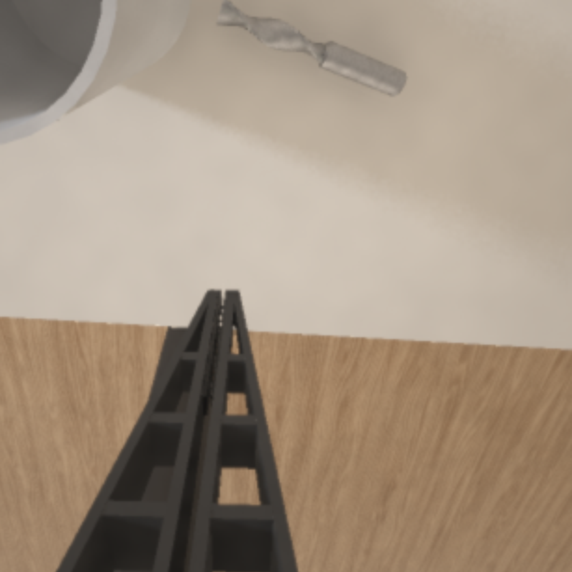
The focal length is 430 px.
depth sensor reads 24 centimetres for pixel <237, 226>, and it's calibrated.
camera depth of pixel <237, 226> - 24 centimetres
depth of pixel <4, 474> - 165 centimetres
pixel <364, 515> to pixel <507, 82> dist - 196 centimetres
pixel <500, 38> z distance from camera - 19 centimetres
